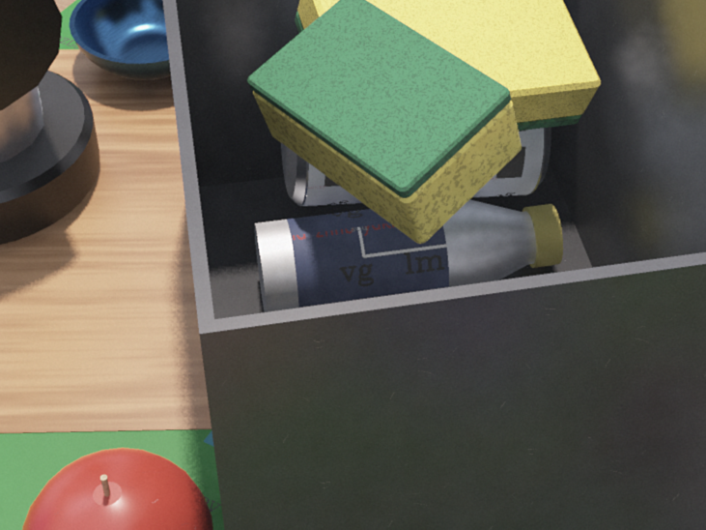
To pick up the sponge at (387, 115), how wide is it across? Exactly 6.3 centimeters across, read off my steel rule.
6.3 centimeters

